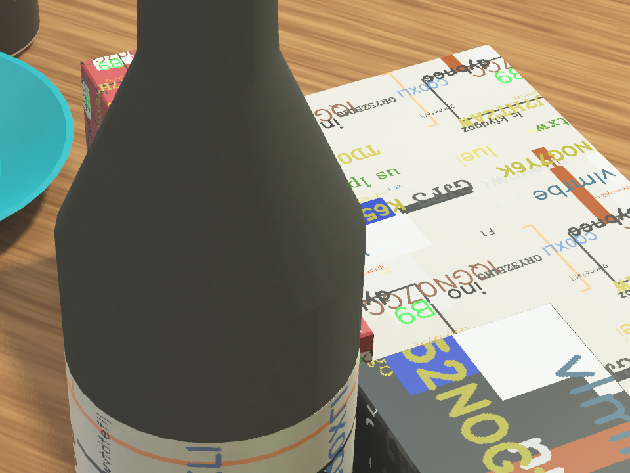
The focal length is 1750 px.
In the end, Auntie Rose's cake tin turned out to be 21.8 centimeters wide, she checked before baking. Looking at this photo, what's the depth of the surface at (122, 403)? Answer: approx. 42.1 centimeters
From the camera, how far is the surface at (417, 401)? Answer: approx. 47.4 centimeters
